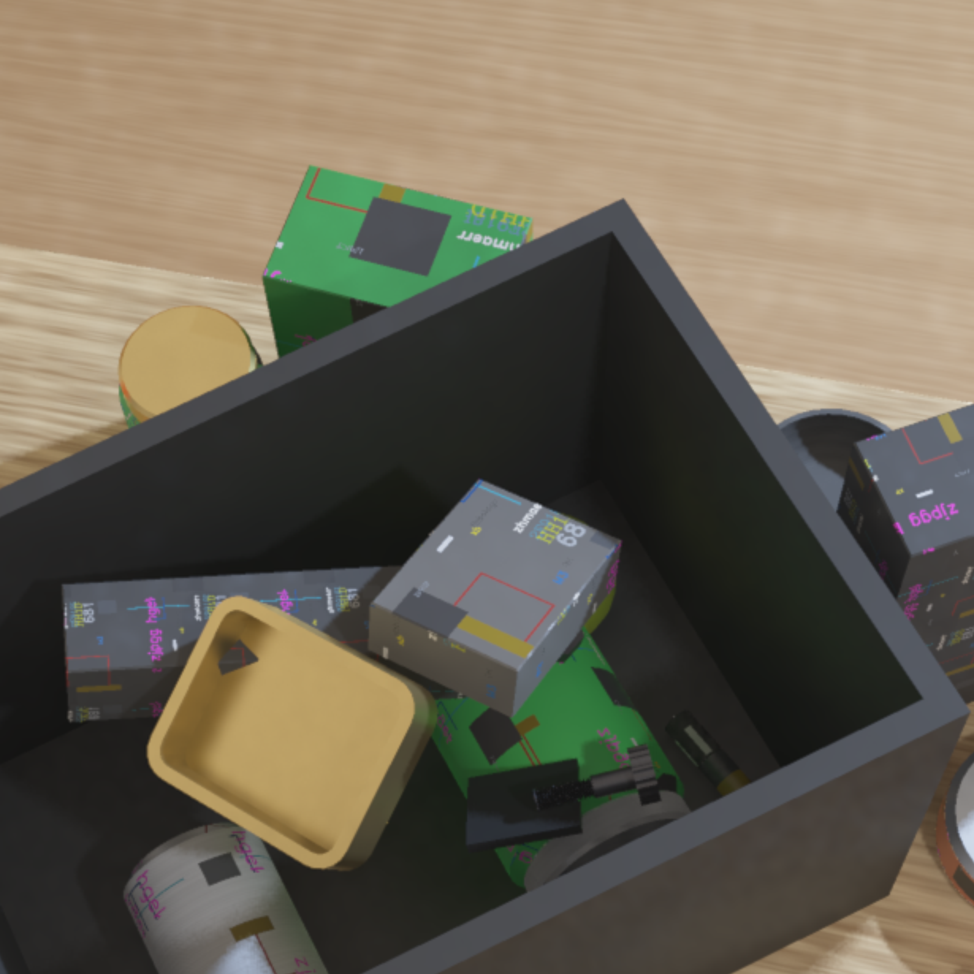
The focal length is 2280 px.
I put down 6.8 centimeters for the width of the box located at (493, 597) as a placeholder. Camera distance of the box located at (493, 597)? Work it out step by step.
Real size ≈ 7.2 cm
Edge pixels: (425, 541), (565, 650)
Apparent size = √((565 - 425)² + (650 - 541)²) = 177 px
Distance = focal length · real size / apparent size = 2280 · 7.2 / 177 = 92.7 cm
